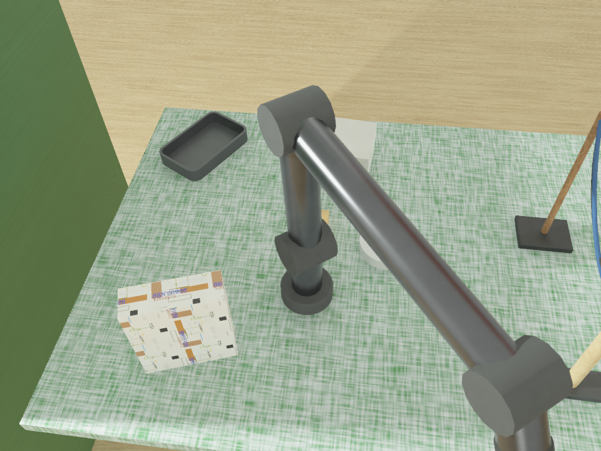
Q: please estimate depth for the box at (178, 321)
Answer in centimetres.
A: 84.4
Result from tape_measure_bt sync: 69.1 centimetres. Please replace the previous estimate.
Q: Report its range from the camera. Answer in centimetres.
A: 69.1
